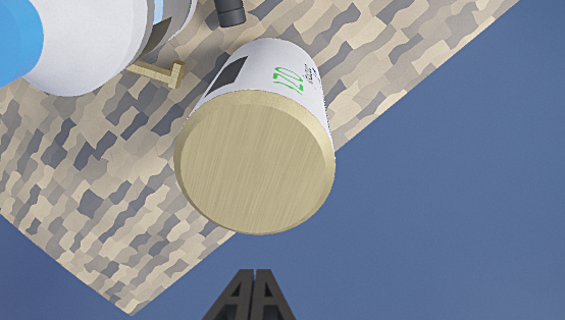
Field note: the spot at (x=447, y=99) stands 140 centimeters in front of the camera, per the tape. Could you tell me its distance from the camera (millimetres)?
It's 1400 mm.
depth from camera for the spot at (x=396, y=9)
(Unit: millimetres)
Depth: 323 mm.
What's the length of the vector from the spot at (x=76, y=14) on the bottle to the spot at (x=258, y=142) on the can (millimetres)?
Straight line: 109 mm.
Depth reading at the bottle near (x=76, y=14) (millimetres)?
167 mm.
